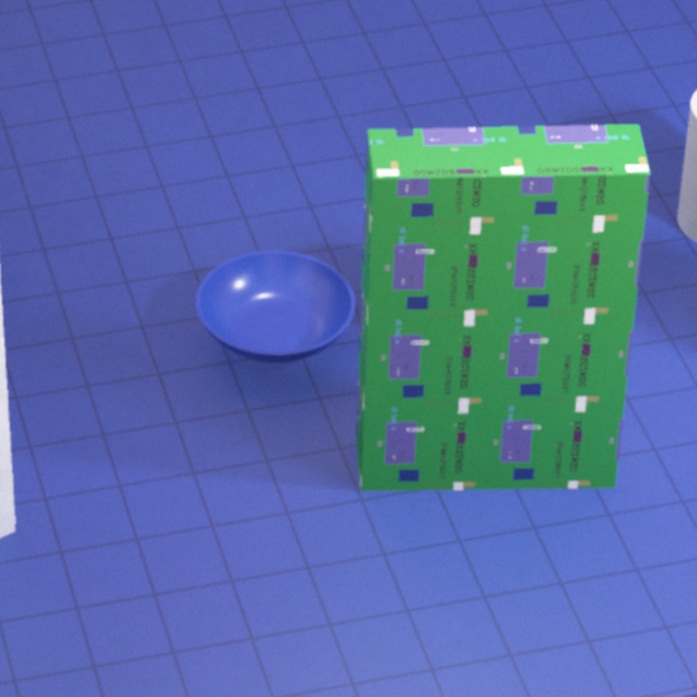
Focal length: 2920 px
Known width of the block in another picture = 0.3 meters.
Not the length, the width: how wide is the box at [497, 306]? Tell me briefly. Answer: For the box at [497, 306], the width is 0.18 meters.
